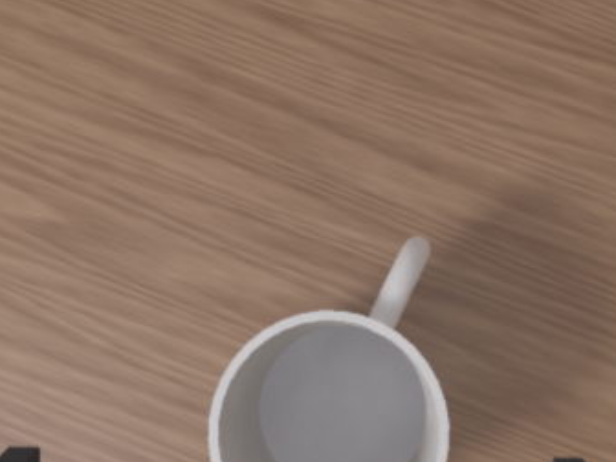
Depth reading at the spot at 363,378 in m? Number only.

0.343

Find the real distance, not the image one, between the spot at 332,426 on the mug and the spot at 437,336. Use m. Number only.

0.059

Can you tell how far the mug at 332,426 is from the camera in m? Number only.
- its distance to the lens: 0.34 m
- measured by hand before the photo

0.34

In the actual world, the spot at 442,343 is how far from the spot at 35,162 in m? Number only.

0.201

